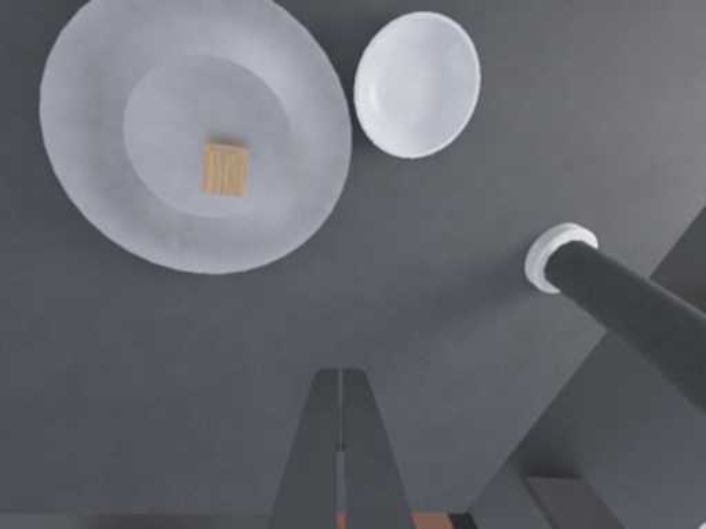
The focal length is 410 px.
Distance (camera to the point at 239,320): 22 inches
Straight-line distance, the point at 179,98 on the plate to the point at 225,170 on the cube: 3 inches.
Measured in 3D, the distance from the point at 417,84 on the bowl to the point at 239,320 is 15 inches.
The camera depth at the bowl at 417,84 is 18 inches.
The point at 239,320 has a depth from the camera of 22 inches.
